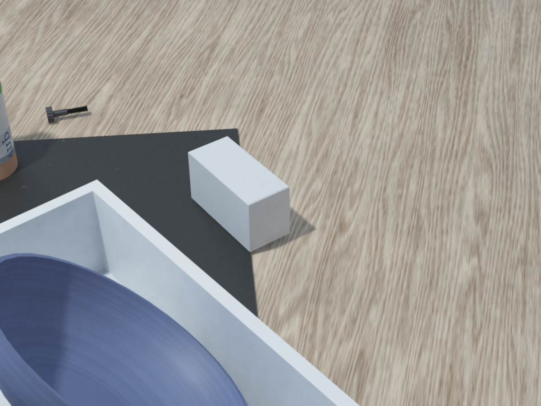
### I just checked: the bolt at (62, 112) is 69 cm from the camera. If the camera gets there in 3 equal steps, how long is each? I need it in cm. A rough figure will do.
23

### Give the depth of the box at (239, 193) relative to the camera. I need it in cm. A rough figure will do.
56

